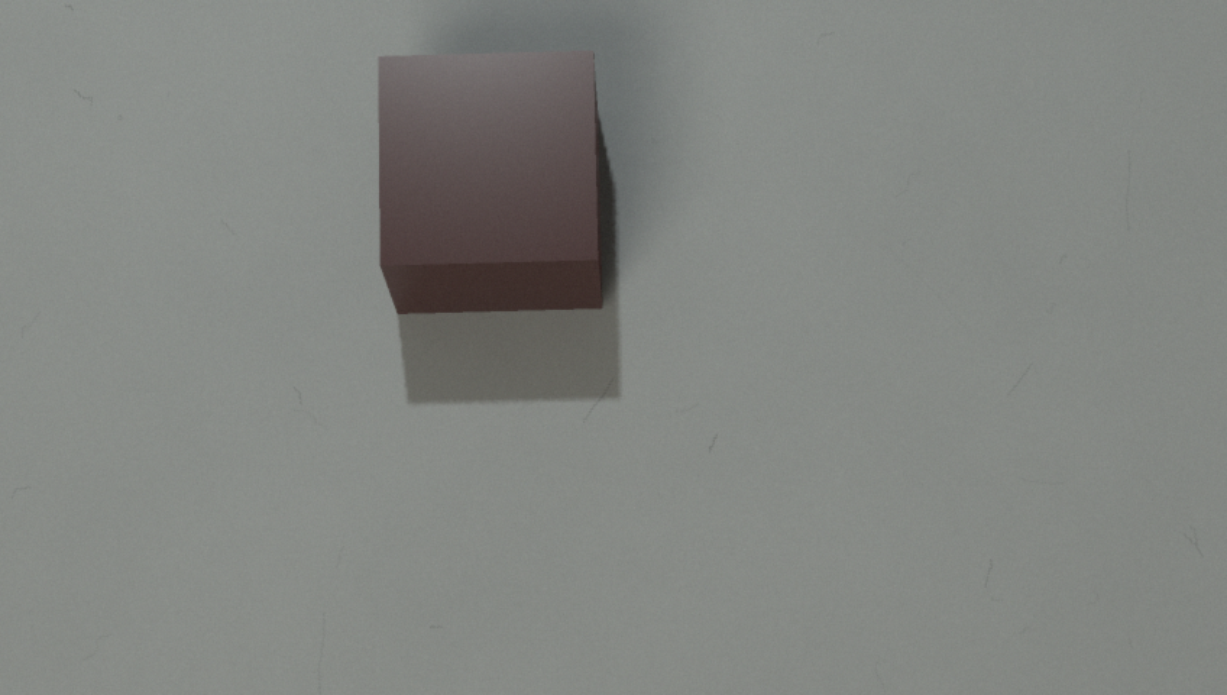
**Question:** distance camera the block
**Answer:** 54.8 cm.

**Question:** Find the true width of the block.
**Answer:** 3.6 cm.

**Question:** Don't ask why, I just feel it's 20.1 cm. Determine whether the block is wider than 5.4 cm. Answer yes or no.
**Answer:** No.

